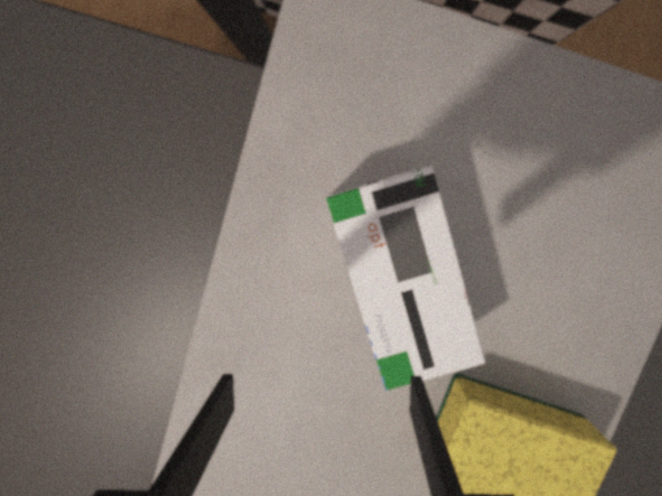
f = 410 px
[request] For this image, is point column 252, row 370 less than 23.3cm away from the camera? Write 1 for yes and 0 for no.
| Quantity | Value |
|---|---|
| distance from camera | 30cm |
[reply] 0
